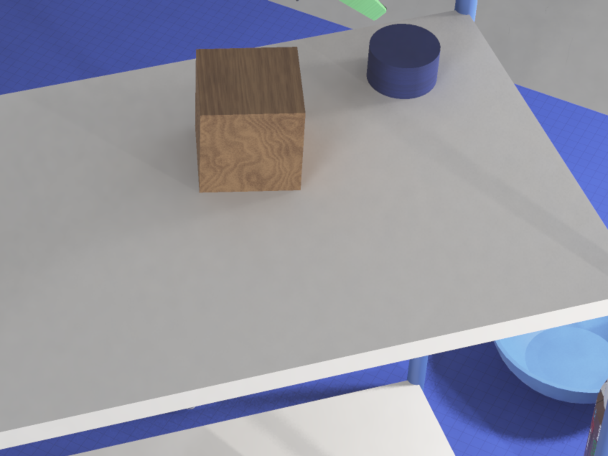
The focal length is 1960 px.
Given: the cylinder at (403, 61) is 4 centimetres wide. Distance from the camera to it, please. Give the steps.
Physical size = 4.0 cm (from the question)
Edge pixels: (368, 57), (437, 64)
Apparent size = √((437 − 368)² + (64 − 57)²) = 69 px
Distance = focal length × physical size ÷ apparent size = 1960 × 4.0 ÷ 69 = 113.6 cm
